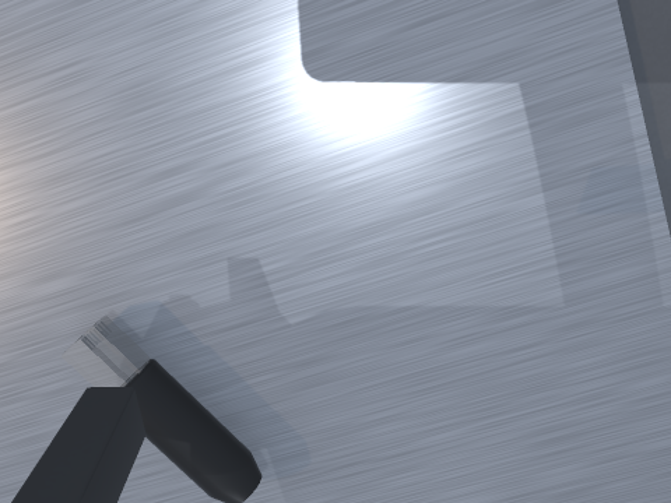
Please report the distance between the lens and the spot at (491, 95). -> About 5.5 inches.
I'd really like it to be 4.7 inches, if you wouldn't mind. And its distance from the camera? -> About 5.5 inches.
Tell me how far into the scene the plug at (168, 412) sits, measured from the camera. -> About 6.1 inches.
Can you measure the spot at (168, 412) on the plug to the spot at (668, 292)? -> About 4.7 inches.
